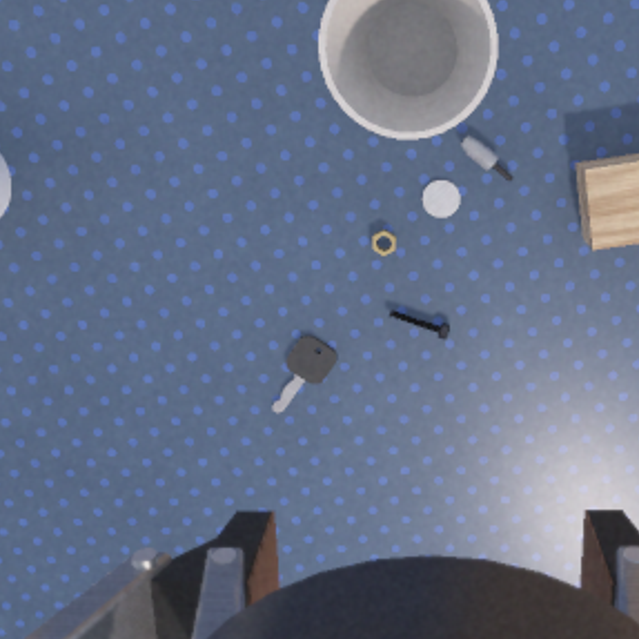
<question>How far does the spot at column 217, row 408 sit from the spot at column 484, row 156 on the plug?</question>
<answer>22.4cm</answer>
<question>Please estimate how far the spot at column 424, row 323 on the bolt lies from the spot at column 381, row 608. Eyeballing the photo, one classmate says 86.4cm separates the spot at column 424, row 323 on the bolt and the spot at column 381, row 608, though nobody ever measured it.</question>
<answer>37.1cm</answer>
